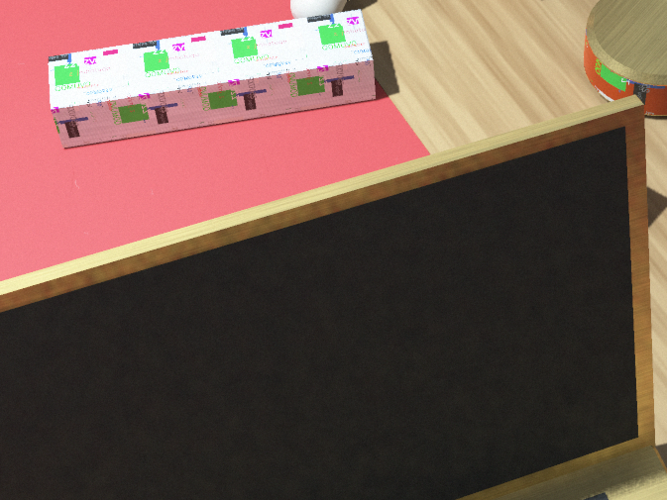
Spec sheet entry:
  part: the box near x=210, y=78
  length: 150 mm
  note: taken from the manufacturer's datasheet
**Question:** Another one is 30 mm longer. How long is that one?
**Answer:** 180 mm

